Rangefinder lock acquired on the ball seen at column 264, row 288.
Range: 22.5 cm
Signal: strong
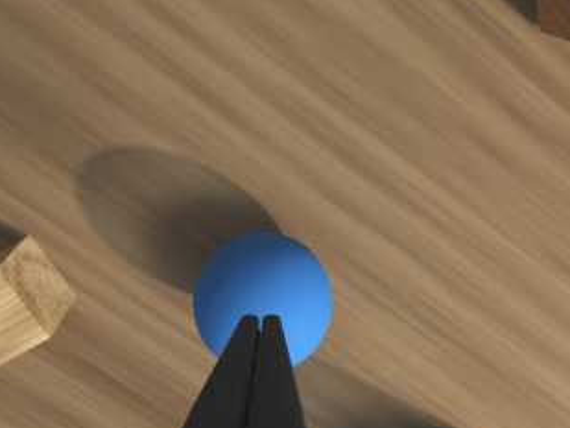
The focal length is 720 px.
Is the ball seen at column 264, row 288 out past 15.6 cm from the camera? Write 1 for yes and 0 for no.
1
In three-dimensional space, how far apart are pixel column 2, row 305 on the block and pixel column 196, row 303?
approximately 6.5 cm
